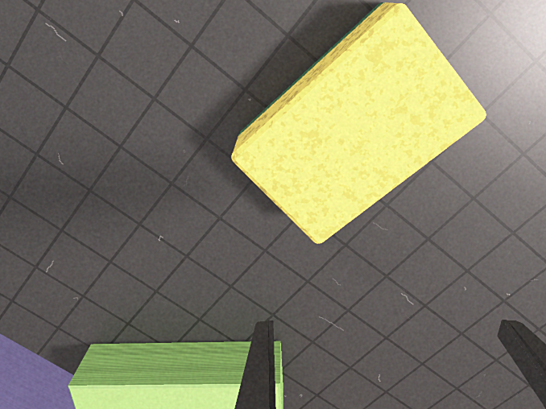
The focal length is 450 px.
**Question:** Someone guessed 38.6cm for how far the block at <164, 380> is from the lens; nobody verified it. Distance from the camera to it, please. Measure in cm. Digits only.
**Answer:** 25.2

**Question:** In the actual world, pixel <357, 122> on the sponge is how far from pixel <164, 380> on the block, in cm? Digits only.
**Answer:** 17.5

